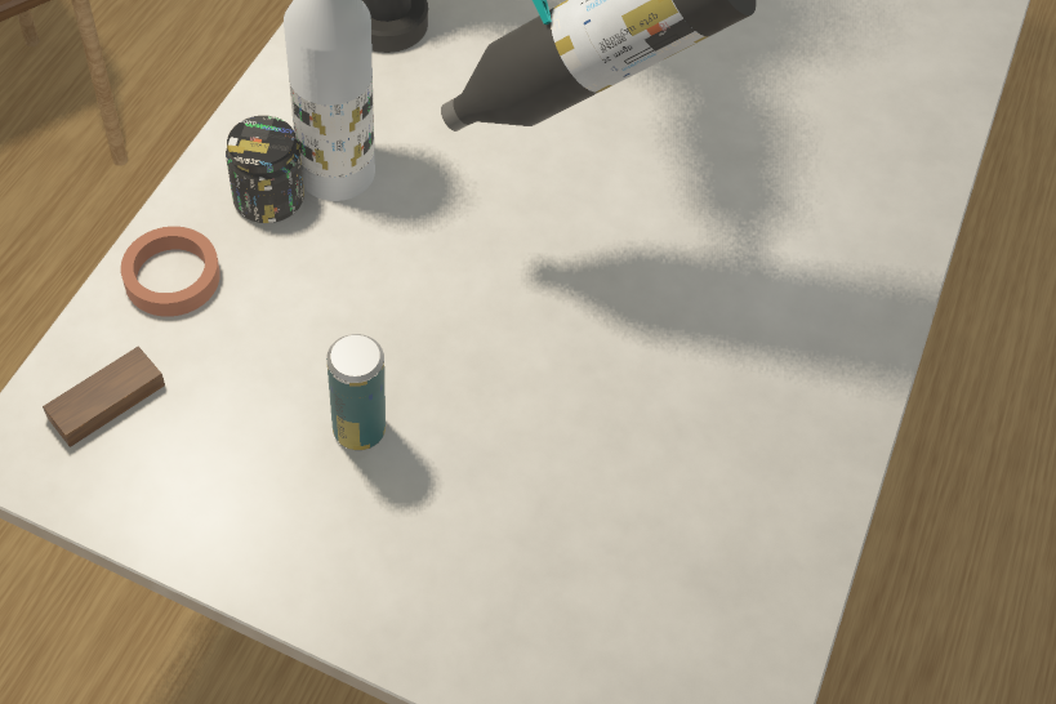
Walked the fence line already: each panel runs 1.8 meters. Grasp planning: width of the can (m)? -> 0.05 meters
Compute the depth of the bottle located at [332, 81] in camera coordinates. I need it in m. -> 1.39 meters
